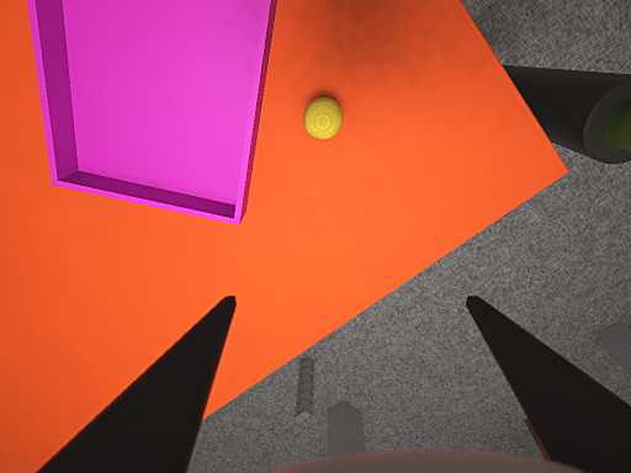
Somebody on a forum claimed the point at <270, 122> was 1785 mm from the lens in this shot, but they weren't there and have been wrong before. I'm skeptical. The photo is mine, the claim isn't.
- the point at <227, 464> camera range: 2222 mm.
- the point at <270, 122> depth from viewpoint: 396 mm.
